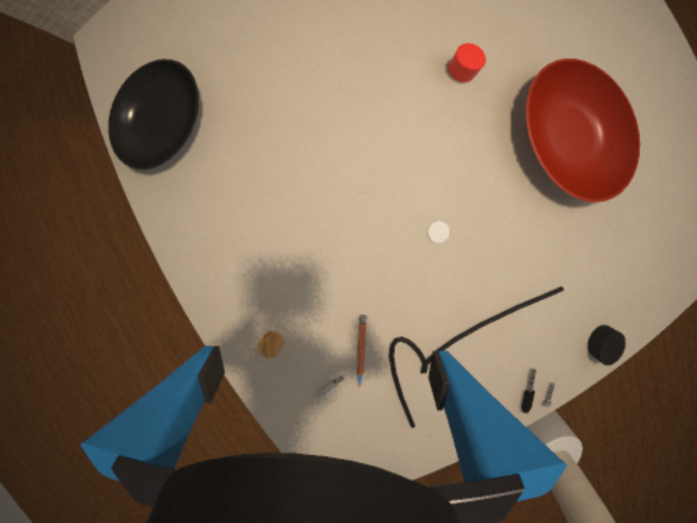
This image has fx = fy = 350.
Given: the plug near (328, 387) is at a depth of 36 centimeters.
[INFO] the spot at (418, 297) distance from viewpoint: 35 centimeters
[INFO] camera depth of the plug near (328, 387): 36 centimeters
